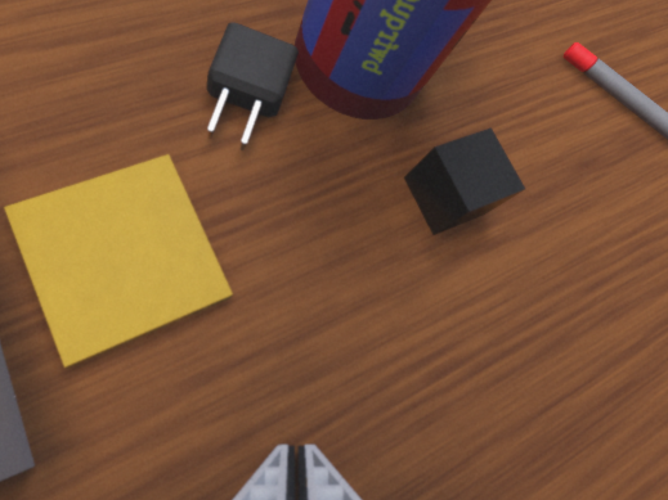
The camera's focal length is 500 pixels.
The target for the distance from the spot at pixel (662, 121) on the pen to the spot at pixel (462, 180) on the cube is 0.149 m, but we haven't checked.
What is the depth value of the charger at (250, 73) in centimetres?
18.3
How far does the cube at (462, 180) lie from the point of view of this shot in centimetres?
18.3
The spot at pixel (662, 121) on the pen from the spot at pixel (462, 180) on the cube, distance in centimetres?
13.2
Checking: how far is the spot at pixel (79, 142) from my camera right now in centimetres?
17.3
